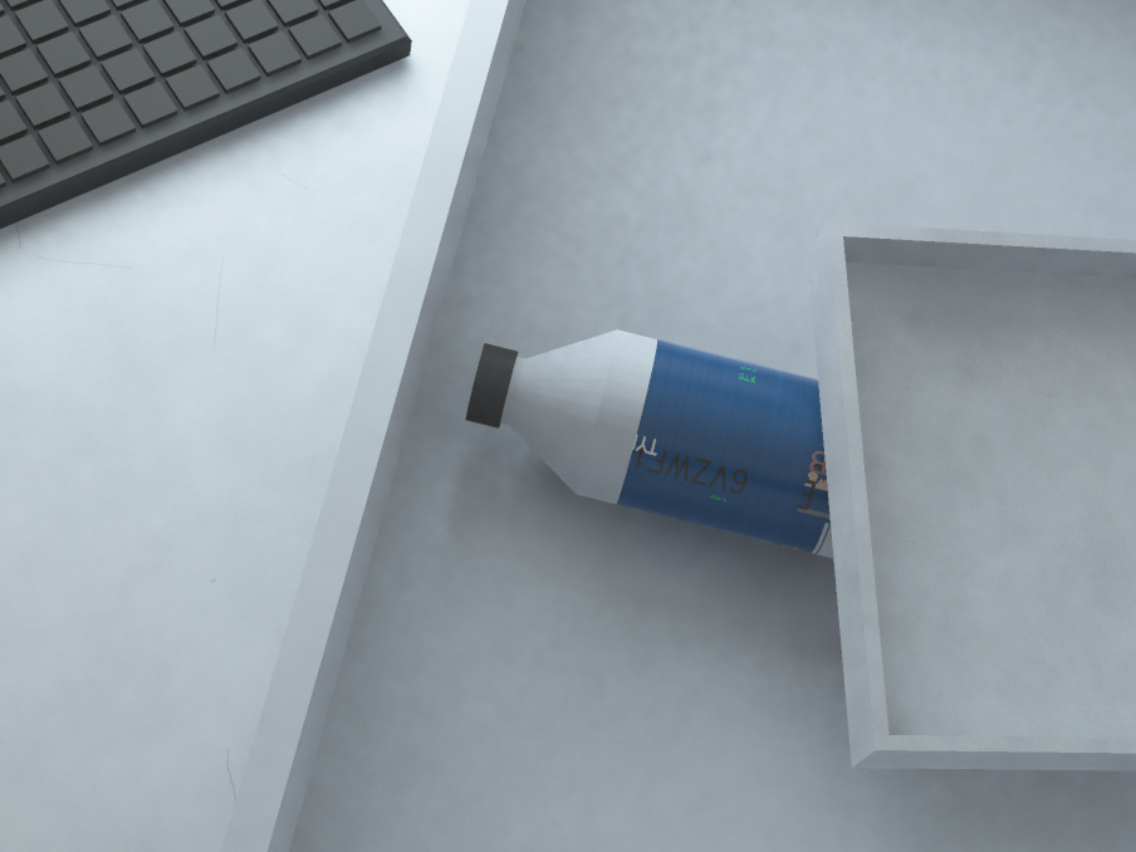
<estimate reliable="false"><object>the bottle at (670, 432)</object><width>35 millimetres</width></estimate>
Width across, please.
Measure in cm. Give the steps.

Distance ≈ 100.0 cm
Edge pixels: (642, 511), (684, 346)
Size in the image = √((684 - 642)² + (511 - 346)²) = 170 px
Focal length ≈ 2700 px
Physical size = distance · size in the image / focal length = 100.0 · 170 / 2700 = 6.3 cm
